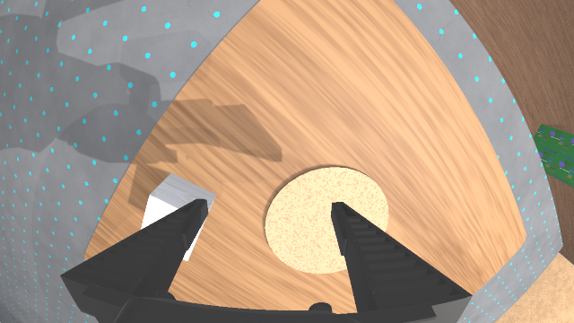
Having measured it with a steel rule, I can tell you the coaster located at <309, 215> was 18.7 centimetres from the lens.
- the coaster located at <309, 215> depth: 18.7 centimetres
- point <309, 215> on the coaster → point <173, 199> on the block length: 9.6 centimetres
